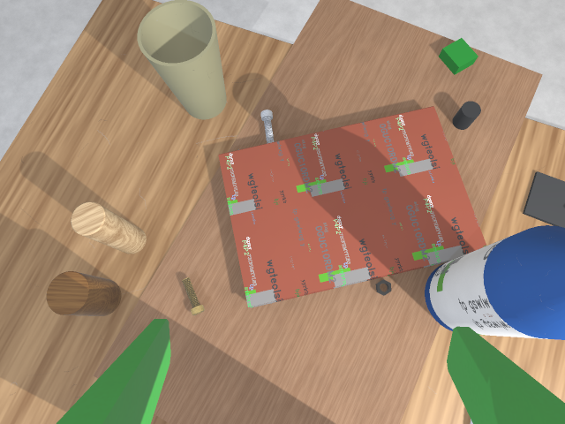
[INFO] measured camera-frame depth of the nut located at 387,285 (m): 0.37
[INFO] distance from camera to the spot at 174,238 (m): 0.398
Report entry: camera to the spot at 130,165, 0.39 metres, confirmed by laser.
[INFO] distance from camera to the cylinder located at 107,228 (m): 0.296
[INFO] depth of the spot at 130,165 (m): 0.39
